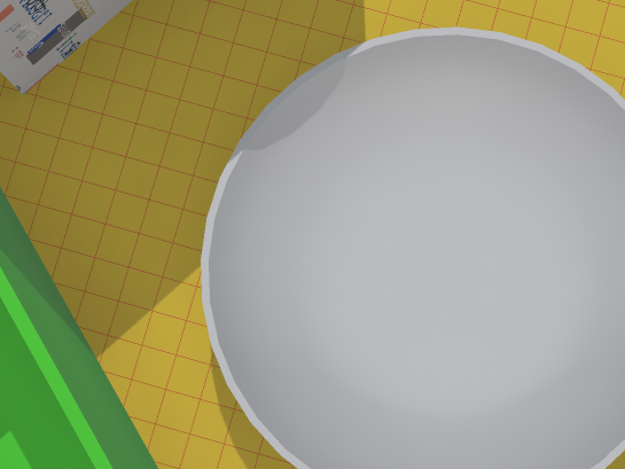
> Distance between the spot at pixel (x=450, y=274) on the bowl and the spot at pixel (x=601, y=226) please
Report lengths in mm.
I get 63 millimeters.
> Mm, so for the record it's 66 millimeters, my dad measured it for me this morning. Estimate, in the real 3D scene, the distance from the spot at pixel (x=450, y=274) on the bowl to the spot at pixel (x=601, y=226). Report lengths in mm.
66 millimeters
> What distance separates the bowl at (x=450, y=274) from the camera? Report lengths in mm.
It's 765 millimeters away.
